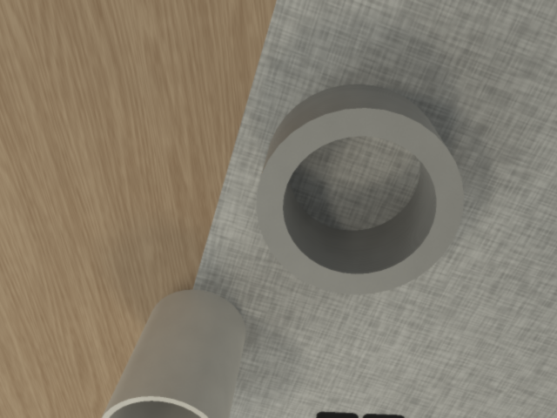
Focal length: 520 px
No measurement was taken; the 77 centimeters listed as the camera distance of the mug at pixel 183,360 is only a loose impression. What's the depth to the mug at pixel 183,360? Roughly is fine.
Seen from the camera, the mug at pixel 183,360 lies at a depth of 29 centimeters.
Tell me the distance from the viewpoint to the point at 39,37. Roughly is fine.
The scene depth at the point at 39,37 is 28 centimeters.
